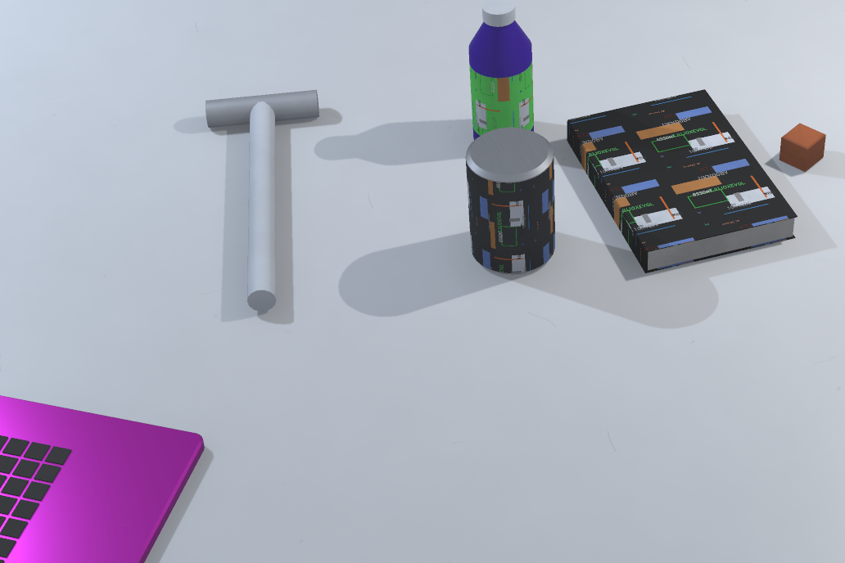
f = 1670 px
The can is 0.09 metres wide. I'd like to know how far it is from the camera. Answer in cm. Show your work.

True size = 9.0 cm (as stated)
Endpoints: (468, 201), (553, 200)
Apparent size = √((553 - 468)² + (201 - 200)²) = 85 px
Distance from the camera = focal length × true size / apparent size = 1670 × 9.0 / 85 = 176.8 cm
